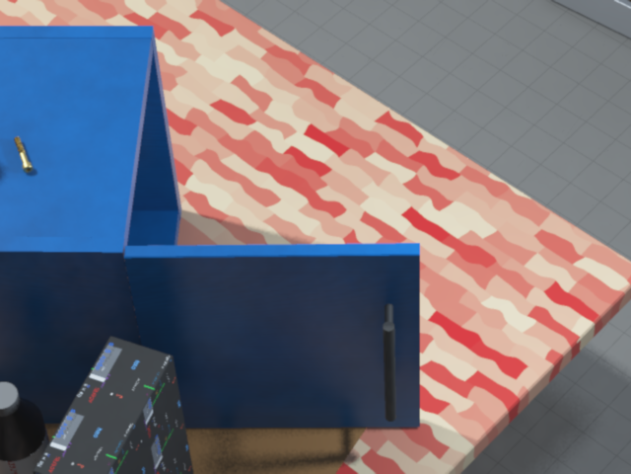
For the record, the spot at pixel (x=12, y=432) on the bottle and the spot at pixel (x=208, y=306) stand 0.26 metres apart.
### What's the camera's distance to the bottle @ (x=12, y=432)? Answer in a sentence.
The camera is 2.08 metres from the bottle @ (x=12, y=432).

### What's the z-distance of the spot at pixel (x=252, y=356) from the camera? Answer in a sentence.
The camera is 2.13 metres from the spot at pixel (x=252, y=356).

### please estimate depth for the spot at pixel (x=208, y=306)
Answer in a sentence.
That's 2.06 metres.

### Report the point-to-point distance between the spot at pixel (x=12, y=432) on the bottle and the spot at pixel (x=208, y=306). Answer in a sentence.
It comes to 0.26 metres.

